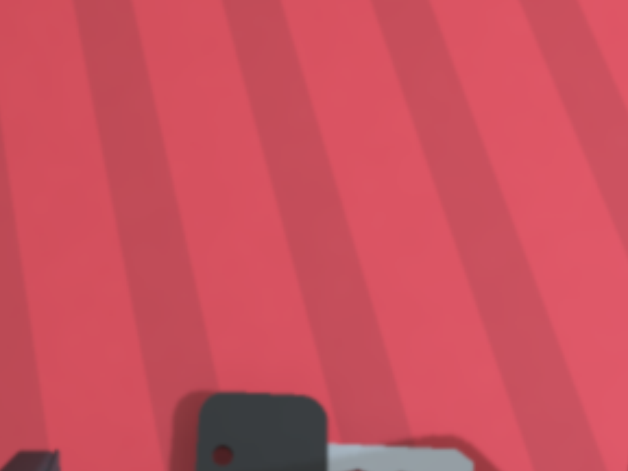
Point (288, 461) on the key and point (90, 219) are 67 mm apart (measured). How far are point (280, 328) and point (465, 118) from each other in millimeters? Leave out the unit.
66

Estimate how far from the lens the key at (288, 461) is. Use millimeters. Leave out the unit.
164

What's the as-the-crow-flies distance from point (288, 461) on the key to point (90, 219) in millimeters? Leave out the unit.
67

